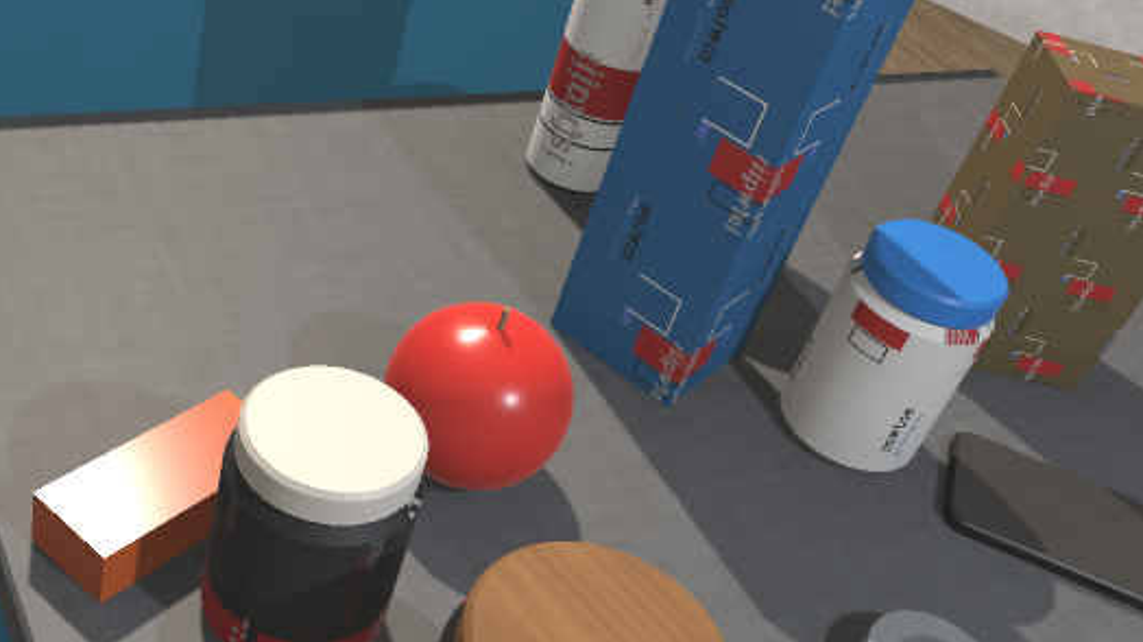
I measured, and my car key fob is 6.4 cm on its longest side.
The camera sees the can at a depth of 70.4 cm.
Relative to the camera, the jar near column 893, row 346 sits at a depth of 58.4 cm.
